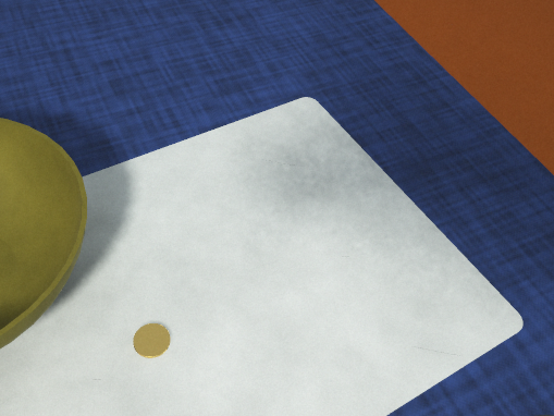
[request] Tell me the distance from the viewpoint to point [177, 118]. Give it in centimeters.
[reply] 48.6 cm
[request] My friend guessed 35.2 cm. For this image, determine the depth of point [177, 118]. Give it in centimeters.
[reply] 48.6 cm
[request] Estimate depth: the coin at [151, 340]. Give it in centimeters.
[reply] 35.5 cm
